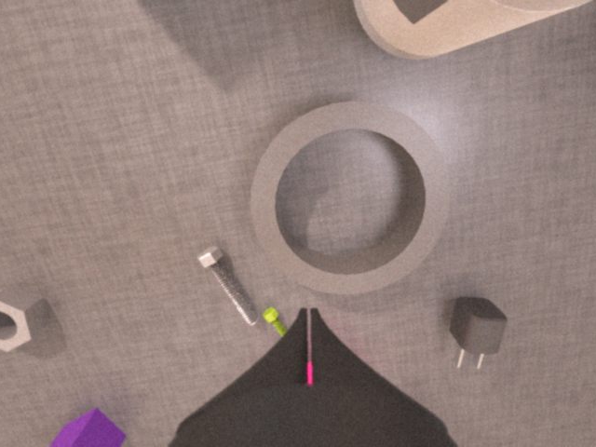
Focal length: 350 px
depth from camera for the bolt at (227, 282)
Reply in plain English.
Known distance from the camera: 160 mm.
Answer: It's 160 mm, as stated.
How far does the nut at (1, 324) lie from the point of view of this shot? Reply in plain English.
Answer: Depth: 168 mm.
